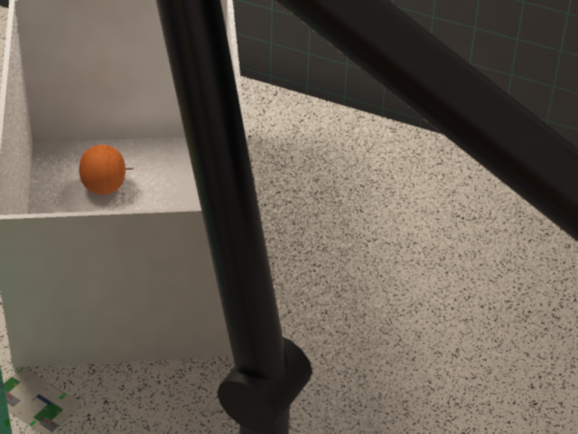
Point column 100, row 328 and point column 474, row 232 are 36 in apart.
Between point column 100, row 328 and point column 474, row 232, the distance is 36 in.
